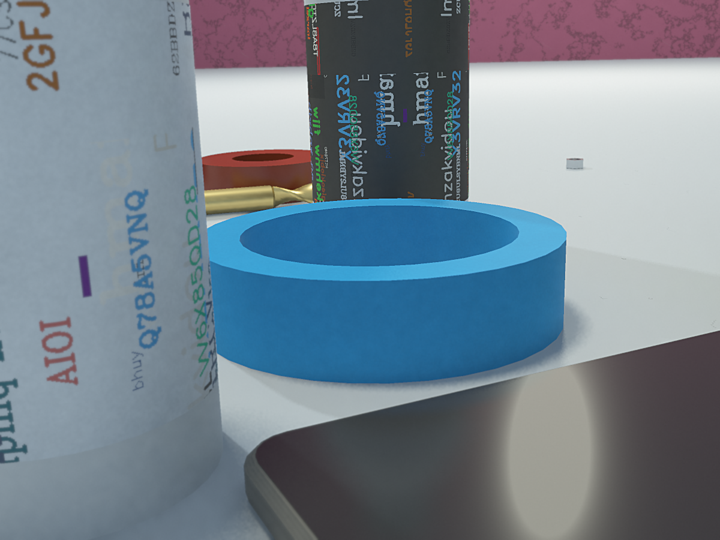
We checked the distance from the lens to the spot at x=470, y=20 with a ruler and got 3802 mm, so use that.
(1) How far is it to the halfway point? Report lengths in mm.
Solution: 1901 mm
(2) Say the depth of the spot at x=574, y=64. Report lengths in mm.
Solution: roughly 3165 mm
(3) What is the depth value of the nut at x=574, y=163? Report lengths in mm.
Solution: roughly 631 mm
